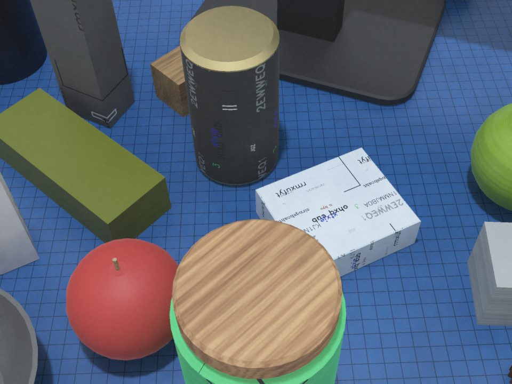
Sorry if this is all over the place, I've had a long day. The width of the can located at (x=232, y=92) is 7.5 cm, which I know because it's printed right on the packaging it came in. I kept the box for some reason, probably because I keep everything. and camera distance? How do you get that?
True size: about 7.5 cm (as stated)
Edges: (186, 95), (278, 95)
Size in pixels = 278 - 186 = 92 px
Focal length: about 660 px
Depth = focal length * true size / size in pixels = 660 * 7.5 / 92 = 53.8 cm
